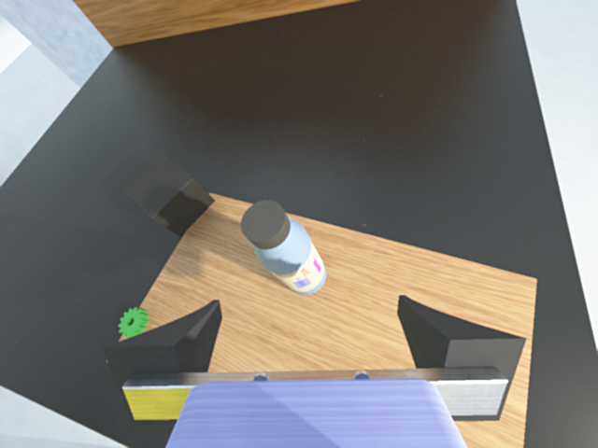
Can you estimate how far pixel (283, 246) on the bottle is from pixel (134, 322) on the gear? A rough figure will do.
22 cm
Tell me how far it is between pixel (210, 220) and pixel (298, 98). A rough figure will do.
23 cm
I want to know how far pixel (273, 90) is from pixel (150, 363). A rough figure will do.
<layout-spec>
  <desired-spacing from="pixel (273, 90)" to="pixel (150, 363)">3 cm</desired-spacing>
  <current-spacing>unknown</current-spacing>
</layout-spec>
44 cm
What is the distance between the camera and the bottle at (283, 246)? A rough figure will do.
17 cm
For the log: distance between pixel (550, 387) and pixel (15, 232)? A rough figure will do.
71 cm
